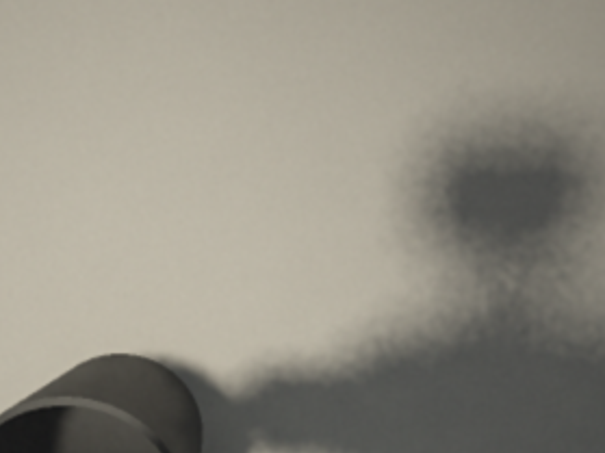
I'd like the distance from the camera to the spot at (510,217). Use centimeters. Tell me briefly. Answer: Maybe 30.4 centimeters.
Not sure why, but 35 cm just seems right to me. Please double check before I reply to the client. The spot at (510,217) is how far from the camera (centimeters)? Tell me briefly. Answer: Maybe 30.4 centimeters.
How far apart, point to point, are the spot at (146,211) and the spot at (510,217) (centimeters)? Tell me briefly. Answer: Estimated: 19.3 centimeters.
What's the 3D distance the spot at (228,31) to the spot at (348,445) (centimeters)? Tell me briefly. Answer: Looks like 22.6 centimeters.
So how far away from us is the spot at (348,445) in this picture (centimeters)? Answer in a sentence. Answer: The camera is 28 centimeters from the spot at (348,445).
